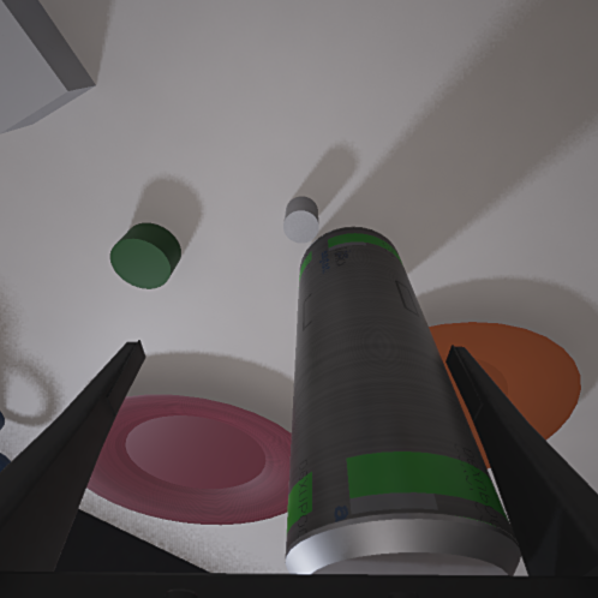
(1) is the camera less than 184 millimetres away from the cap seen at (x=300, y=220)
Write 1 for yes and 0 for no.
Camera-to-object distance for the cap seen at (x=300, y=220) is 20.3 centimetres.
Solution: 0
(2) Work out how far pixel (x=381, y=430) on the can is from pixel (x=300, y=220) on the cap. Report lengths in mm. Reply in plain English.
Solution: A straight line from pixel (x=381, y=430) on the can to pixel (x=300, y=220) on the cap would be 132 millimetres long.
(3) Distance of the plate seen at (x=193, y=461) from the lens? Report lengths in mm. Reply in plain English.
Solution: The depth at the plate seen at (x=193, y=461) is 414 millimetres.
